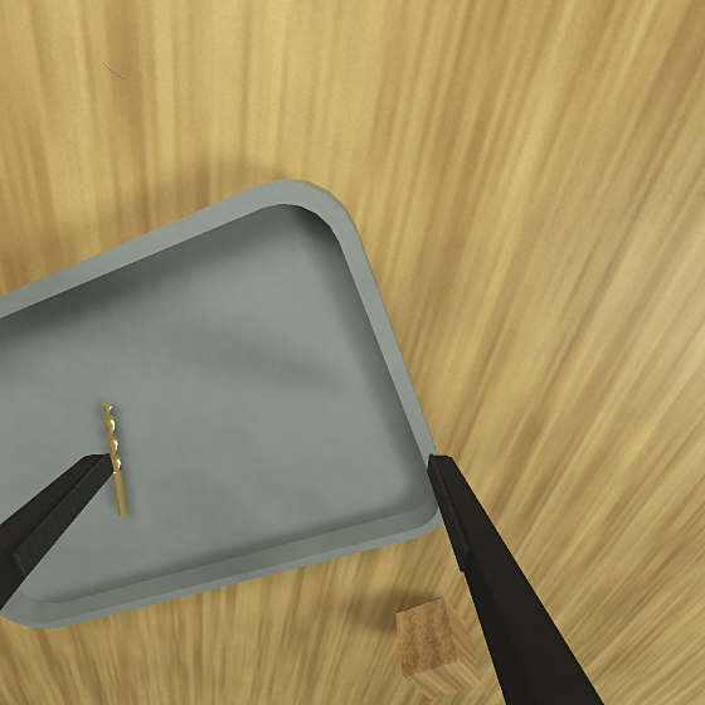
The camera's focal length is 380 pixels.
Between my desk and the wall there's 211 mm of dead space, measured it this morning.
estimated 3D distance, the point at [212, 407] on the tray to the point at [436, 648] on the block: 165 mm.
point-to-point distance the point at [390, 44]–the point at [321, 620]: 263 mm.
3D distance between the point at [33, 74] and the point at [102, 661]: 307 mm.
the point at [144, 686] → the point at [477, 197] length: 349 mm.
